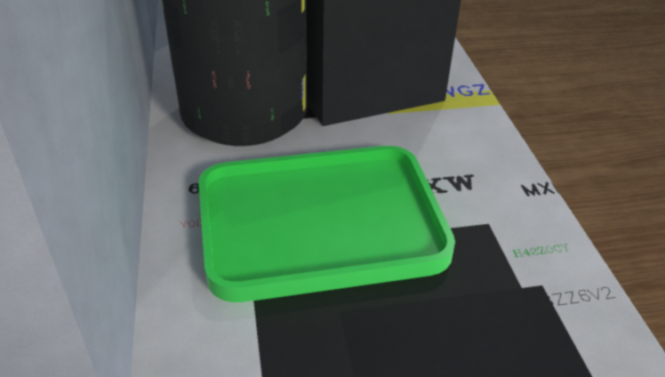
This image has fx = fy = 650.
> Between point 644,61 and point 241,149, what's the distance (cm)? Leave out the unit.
223.1
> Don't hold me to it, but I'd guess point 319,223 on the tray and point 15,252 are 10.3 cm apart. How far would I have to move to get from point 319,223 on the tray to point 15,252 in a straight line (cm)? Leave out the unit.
18.2
